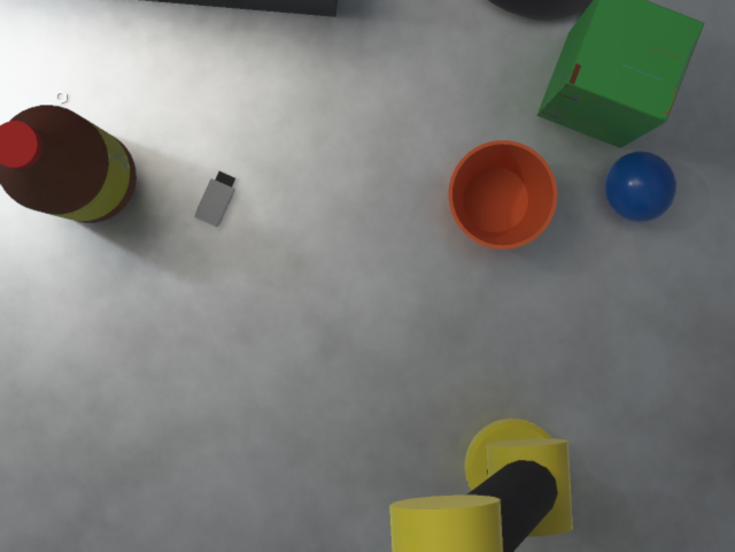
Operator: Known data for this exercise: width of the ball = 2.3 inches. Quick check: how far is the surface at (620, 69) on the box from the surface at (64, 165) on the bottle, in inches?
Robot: 16
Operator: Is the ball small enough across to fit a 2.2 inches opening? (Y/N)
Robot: N
